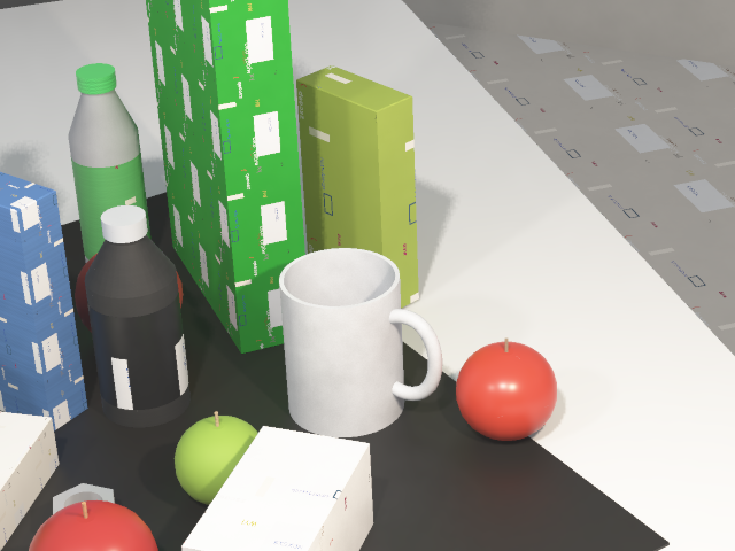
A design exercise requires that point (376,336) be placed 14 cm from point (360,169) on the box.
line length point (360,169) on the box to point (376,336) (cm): 17.1
